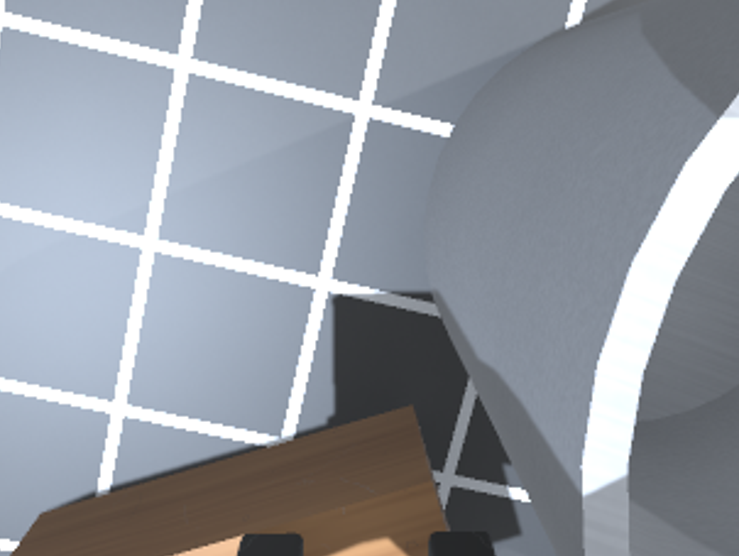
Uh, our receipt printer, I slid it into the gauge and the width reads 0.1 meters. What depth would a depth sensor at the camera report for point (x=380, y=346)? Somewhere near 0.177 meters.
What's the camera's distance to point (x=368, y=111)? The camera is 0.169 meters from point (x=368, y=111).
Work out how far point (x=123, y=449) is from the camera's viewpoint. Point (x=123, y=449) sits about 0.178 meters away.
